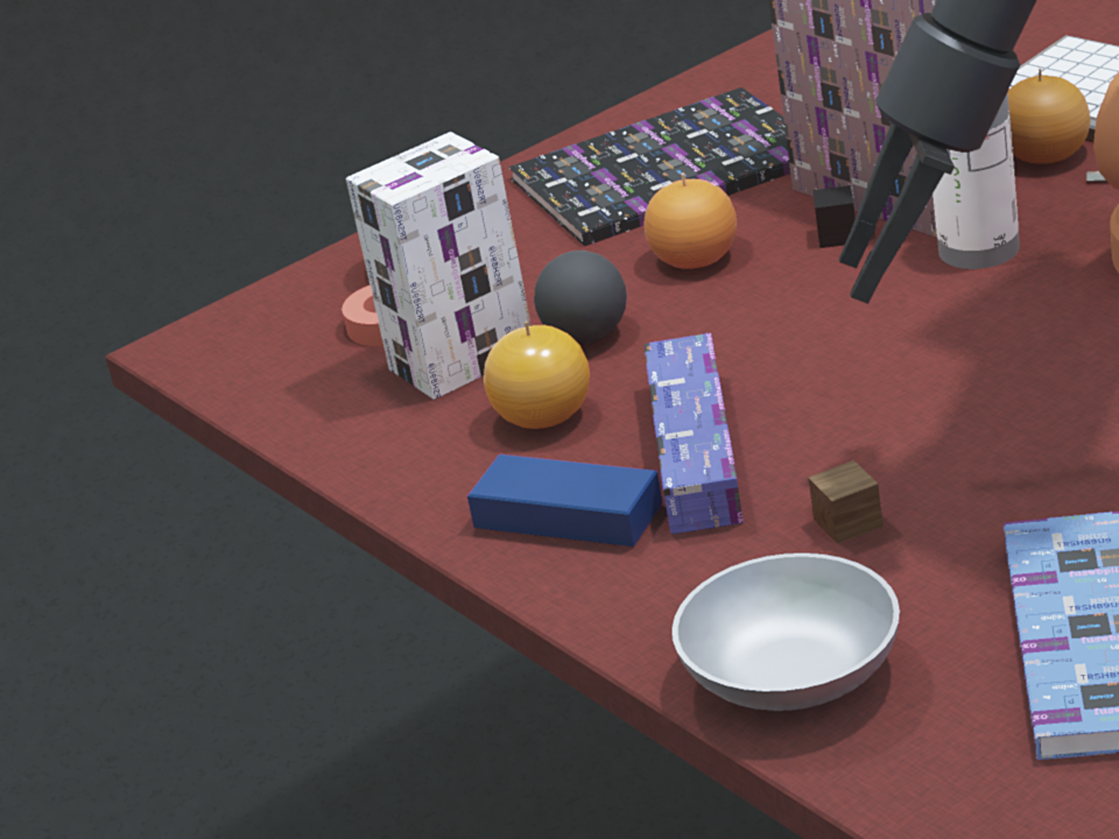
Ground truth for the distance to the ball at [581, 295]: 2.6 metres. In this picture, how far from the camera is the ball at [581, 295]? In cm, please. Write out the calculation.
Distance from the camera ≈ 260.0 cm (as stated)
Answer: 260.0 cm
